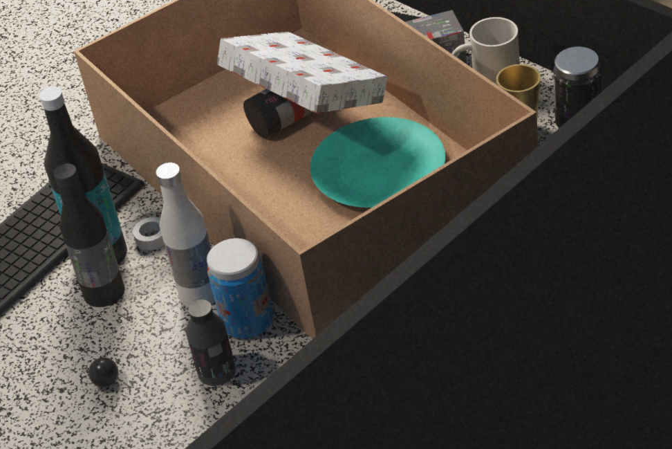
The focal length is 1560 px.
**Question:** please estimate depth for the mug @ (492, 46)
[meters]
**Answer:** 2.38 m

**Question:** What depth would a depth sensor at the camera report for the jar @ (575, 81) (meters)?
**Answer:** 2.27 m

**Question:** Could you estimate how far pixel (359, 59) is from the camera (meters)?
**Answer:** 2.5 m

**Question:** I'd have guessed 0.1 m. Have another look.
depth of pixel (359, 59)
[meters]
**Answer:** 2.5 m

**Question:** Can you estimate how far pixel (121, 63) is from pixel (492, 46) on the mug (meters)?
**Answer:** 0.58 m

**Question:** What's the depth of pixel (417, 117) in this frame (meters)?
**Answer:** 2.42 m

